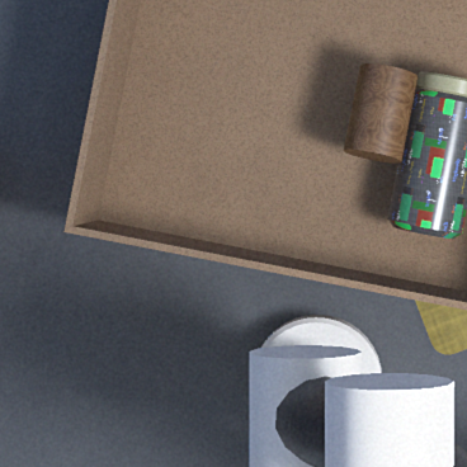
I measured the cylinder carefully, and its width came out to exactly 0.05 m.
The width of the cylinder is 0.05 m.
